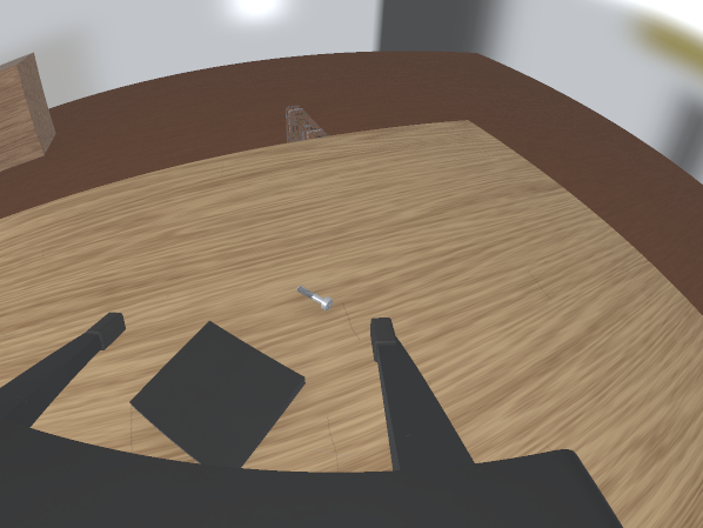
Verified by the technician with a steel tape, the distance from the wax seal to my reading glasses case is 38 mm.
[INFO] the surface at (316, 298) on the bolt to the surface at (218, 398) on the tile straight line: 98 mm
